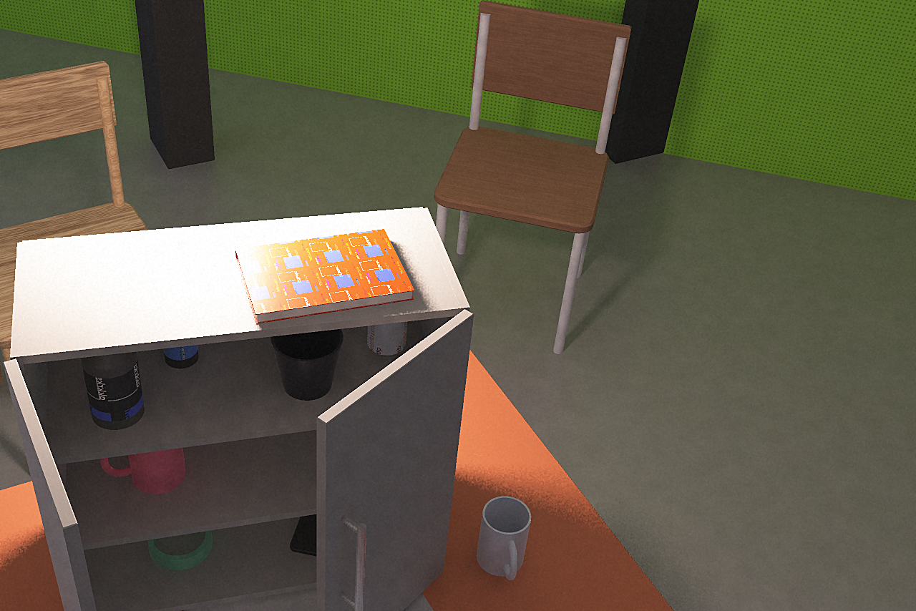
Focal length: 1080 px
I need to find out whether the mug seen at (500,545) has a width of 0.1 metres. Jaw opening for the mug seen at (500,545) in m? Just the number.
0.07
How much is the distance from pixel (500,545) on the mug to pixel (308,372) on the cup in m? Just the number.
0.43
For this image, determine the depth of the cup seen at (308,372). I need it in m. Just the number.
1.35
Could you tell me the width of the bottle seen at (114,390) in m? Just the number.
0.06
